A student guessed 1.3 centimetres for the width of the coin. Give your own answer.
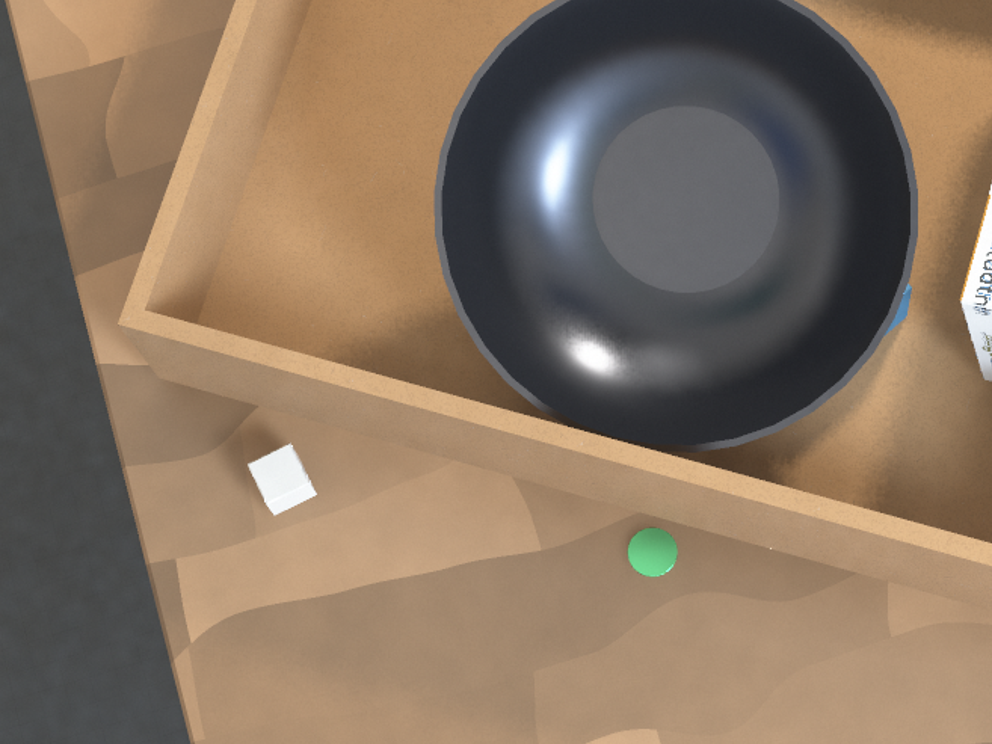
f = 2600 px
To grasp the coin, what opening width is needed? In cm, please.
2
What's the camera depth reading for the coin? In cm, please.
106.8
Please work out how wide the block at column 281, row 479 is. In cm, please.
2
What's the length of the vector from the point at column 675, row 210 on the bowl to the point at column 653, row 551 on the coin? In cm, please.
14
